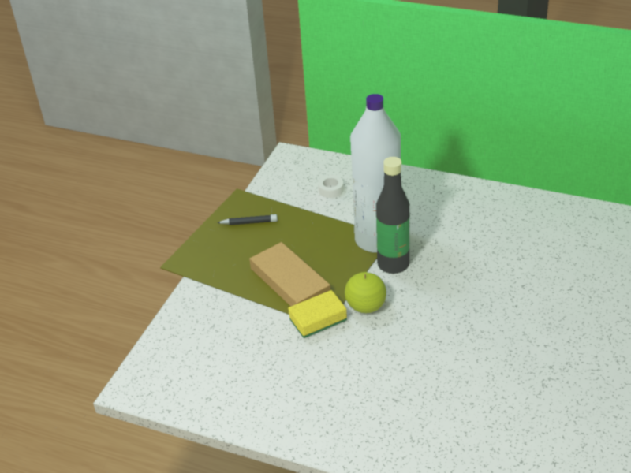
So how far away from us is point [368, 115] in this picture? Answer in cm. I'd say 166 cm.
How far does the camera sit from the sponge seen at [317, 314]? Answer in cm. It's about 167 cm away.
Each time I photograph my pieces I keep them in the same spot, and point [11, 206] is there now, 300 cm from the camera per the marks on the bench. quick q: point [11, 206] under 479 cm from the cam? Yes.
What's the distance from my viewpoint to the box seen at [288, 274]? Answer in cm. The depth is 174 cm.
